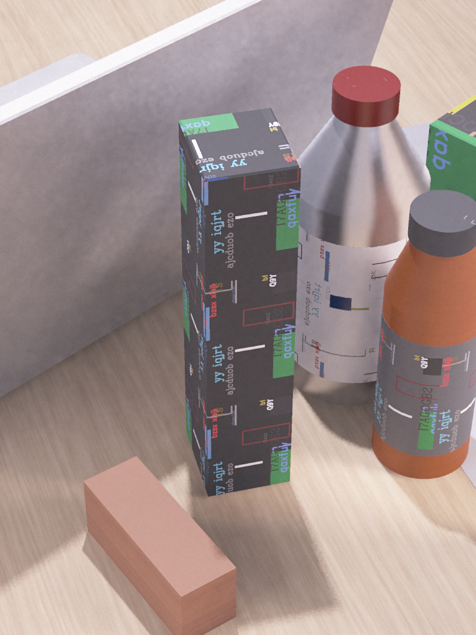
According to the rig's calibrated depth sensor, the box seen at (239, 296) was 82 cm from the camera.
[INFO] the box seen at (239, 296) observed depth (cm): 82
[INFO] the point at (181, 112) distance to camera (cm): 88.5
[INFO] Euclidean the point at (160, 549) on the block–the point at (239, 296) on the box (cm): 13.9
